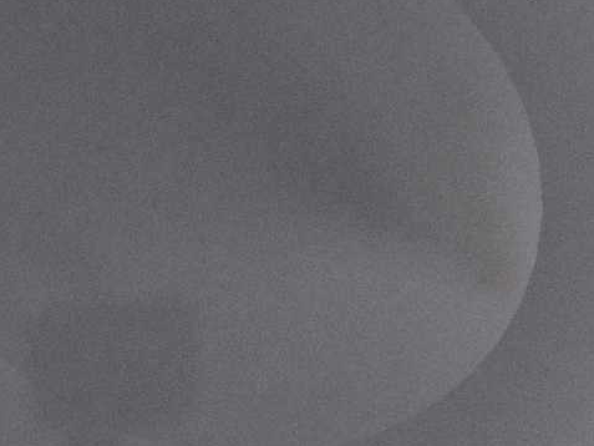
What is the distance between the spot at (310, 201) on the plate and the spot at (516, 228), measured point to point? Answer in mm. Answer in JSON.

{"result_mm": 49}

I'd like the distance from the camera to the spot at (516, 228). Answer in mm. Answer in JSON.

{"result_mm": 153}

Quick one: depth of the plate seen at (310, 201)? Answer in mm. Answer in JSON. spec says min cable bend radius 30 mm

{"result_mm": 155}

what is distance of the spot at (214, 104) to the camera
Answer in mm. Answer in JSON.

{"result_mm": 146}

